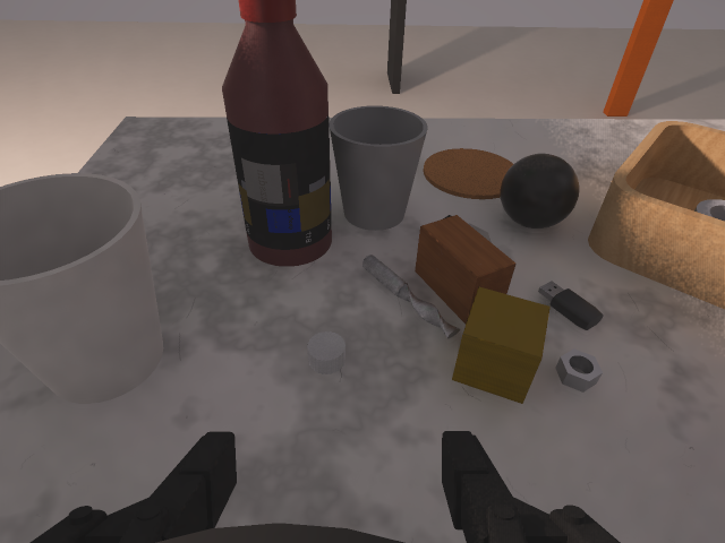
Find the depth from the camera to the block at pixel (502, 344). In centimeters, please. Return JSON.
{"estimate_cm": 22.9}
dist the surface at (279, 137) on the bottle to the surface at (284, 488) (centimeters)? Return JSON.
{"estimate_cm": 18.3}
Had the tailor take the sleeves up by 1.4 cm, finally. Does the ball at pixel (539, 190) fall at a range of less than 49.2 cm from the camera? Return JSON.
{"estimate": true}
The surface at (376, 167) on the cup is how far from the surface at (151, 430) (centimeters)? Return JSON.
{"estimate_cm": 20.8}
